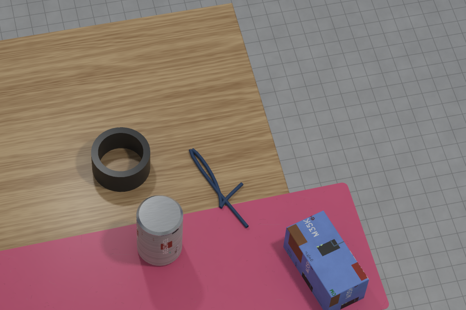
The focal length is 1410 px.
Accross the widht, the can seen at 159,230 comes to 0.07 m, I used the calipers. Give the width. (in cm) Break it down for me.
True size = 7.0 cm (your figure)
No estimate is needed, so the answer is 7.0 cm.
